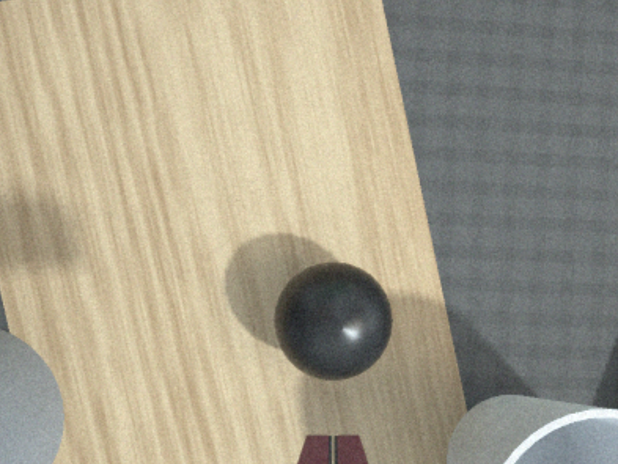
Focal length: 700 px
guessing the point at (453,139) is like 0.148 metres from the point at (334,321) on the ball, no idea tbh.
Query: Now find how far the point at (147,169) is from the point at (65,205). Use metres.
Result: 0.041 metres
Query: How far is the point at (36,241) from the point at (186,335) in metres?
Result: 0.081 metres
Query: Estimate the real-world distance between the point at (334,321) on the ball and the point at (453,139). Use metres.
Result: 0.12 metres
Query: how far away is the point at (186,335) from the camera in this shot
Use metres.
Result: 0.335 metres
